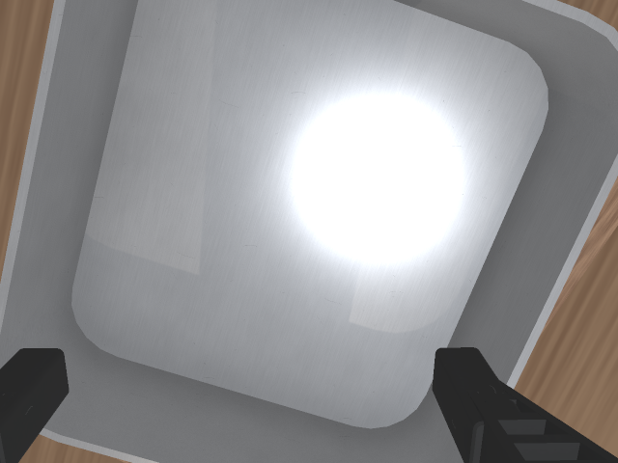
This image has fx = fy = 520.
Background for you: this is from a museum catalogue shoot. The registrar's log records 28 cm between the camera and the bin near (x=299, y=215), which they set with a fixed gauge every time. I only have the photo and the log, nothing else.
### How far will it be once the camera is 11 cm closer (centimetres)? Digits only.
17

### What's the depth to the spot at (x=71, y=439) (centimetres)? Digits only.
23.3

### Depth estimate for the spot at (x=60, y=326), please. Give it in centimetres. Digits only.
27.9

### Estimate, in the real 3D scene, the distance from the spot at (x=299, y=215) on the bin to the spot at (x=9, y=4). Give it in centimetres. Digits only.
17.9

